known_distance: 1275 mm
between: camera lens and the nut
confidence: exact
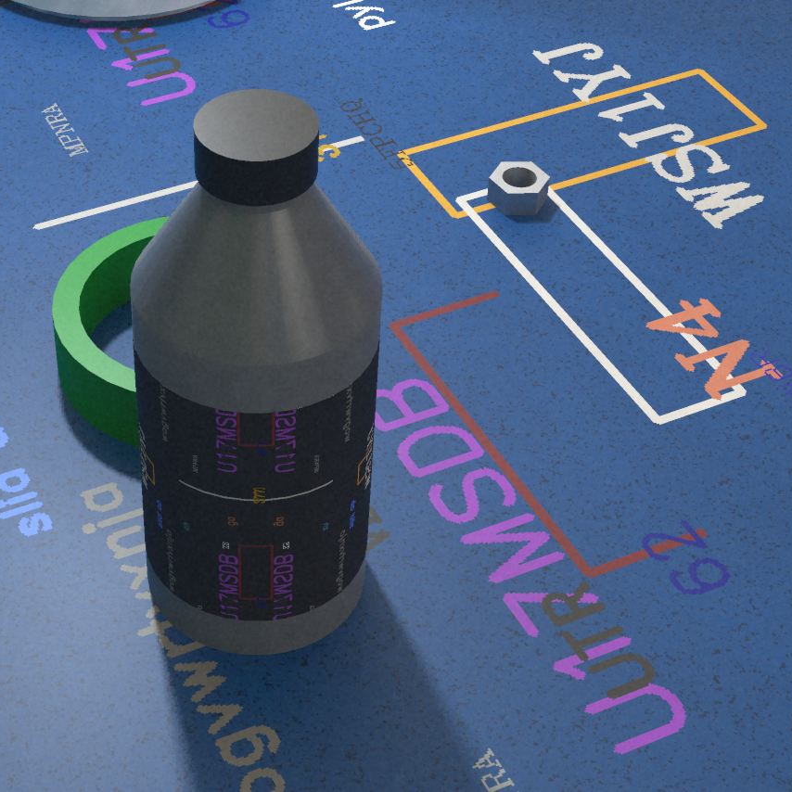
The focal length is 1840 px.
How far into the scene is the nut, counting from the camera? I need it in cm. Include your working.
Depth ≈ 127.5 cm (from the question)
No estimate is needed, so the answer is 127.5 cm.
